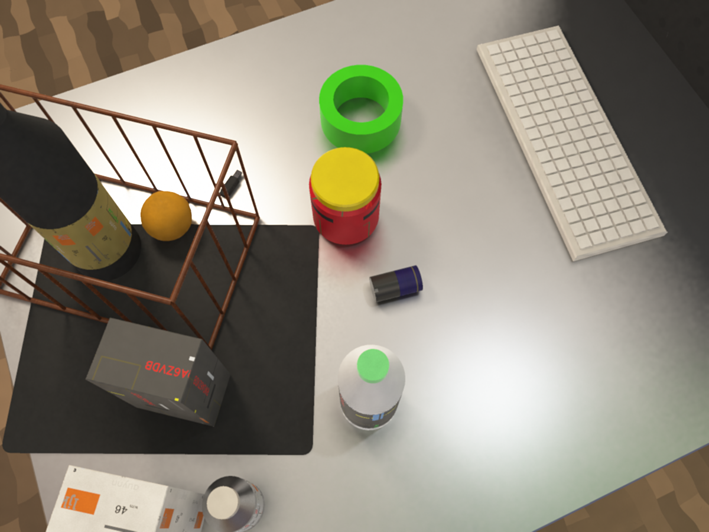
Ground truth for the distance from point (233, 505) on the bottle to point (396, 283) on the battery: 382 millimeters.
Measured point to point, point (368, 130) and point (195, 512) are 611 millimeters apart.
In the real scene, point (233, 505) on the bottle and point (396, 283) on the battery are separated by 382 millimeters, point to point.
